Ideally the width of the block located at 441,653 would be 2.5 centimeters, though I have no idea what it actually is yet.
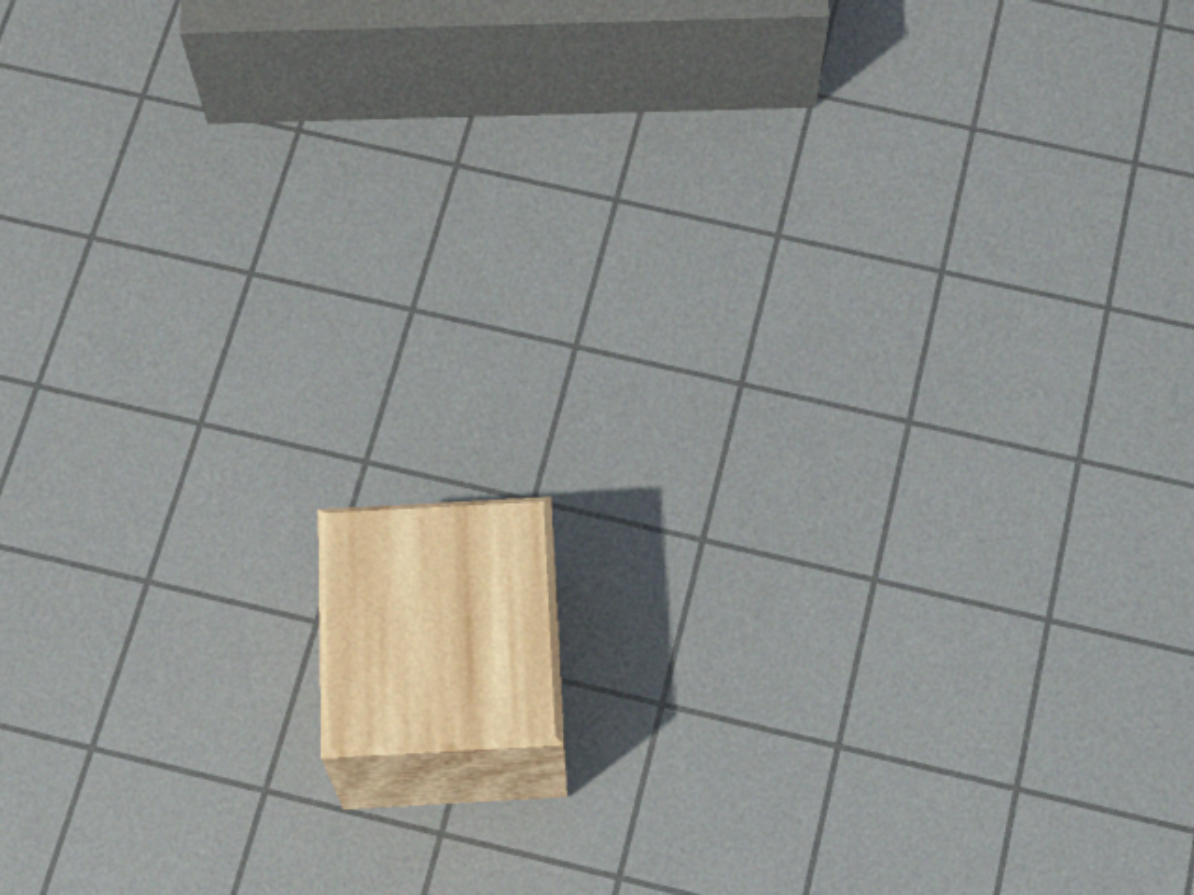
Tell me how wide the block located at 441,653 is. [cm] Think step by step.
Distance from the camera ≈ 34.0 cm
Edge pixels: (322, 659), (559, 647)
Apparent size = √((559 − 322)² + (659 − 647)²) = 237 px
Focal length ≈ 2460 px
True size = distance from the camera × apparent size ÷ focal length = 34.0 × 237 ÷ 2460 = 3.3 cm
